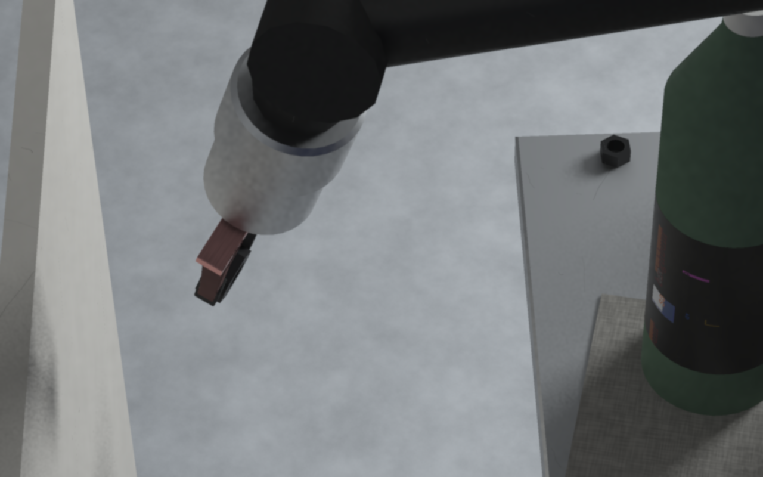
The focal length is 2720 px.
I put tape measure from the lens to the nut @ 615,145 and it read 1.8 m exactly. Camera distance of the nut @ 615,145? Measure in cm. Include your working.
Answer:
Distance = 180.0 cm, as given
So the depth is 180.0 cm.
